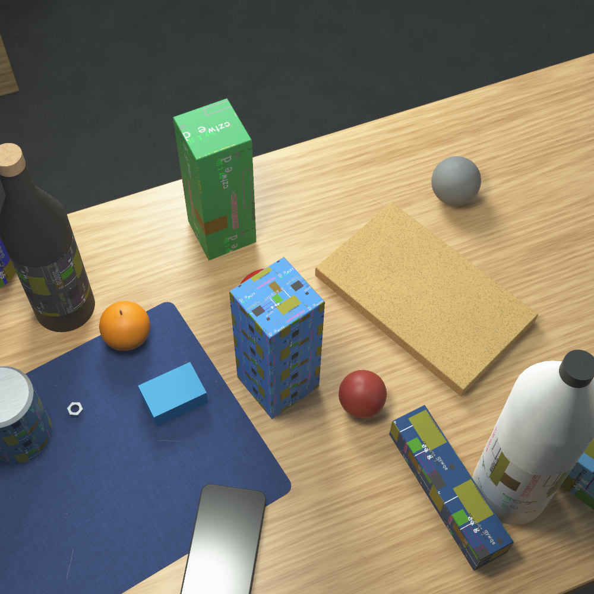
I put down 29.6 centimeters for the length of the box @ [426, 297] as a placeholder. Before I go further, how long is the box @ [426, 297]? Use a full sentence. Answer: The overall length of the box @ [426, 297] works out to 24.6 centimeters.
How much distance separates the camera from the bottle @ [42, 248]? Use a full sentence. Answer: The distance from the camera to the bottle @ [42, 248] is 106.1 centimeters.
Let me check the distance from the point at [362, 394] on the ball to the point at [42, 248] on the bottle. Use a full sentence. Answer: The segment joining the point at [362, 394] on the ball and the point at [42, 248] on the bottle has a length of 39.3 centimeters.
